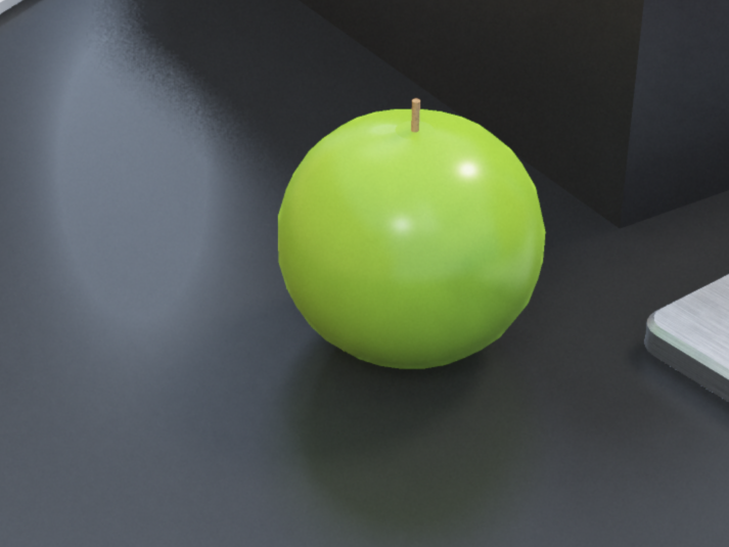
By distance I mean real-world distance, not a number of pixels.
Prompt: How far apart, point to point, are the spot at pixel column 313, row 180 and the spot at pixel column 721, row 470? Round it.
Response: Approximately 15 centimeters

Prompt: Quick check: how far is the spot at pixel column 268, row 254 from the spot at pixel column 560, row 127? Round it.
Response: Approximately 12 centimeters

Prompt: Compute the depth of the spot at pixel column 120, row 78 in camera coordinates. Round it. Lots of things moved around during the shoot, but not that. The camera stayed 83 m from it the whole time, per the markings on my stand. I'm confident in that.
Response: I think there's been a mix-up: it looks like 83 centimeters, not 83 m.

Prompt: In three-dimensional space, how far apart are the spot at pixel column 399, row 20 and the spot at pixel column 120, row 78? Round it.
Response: Approximately 11 centimeters

